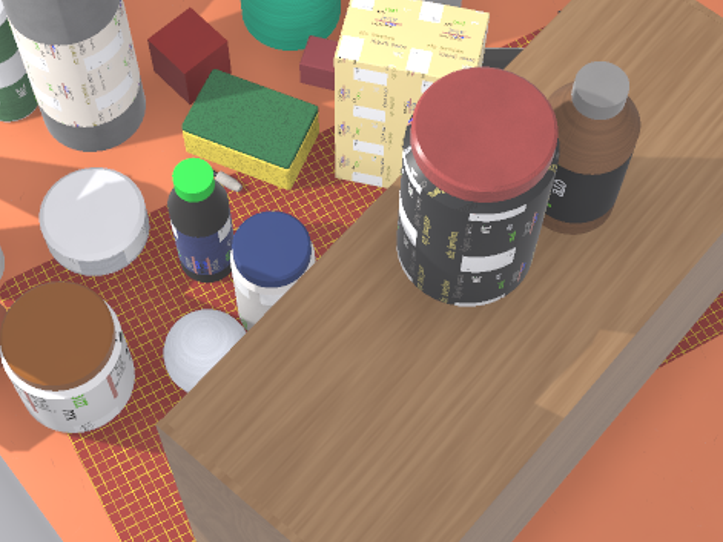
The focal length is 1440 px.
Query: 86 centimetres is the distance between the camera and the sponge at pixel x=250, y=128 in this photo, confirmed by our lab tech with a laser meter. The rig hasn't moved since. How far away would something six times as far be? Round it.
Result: 516 centimetres
